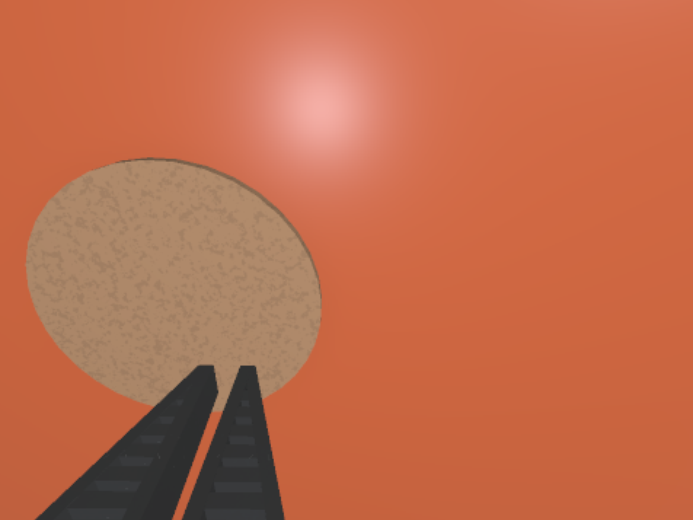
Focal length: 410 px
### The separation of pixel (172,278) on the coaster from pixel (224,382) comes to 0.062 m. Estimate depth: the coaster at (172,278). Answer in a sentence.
The range from the camera to the coaster at (172,278) is 0.184 m.

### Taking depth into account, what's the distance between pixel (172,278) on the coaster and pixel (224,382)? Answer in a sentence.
Pixel (172,278) on the coaster and pixel (224,382) are 0.062 m apart.

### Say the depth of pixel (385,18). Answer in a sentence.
Measured from the camera, pixel (385,18) is 0.148 m away.

